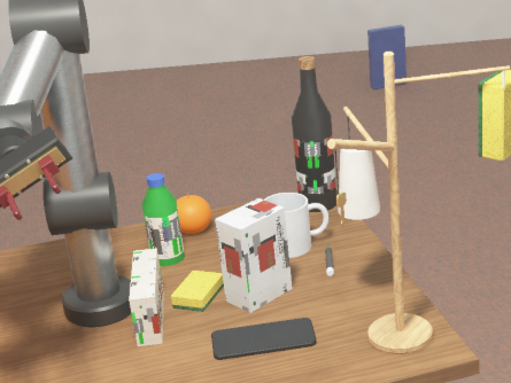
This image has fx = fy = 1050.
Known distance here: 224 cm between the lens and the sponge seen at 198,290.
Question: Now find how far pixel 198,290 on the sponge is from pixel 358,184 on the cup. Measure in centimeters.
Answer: 44 cm.

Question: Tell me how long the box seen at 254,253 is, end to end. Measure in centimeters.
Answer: 22 cm.

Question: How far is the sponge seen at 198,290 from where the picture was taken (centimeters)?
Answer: 224 cm.

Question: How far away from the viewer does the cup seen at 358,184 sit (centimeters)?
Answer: 207 cm.

